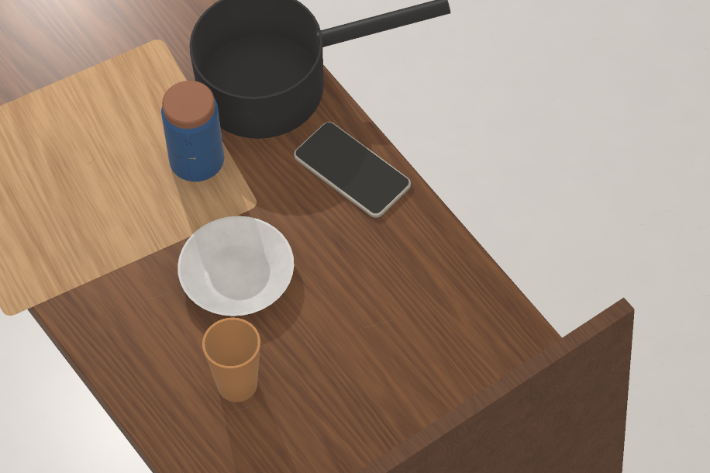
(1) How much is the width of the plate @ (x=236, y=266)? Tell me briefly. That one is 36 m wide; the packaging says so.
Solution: 36 m can't be right. It looks like about 0.14 m.
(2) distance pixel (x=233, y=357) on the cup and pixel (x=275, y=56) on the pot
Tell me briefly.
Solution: roughly 0.46 m
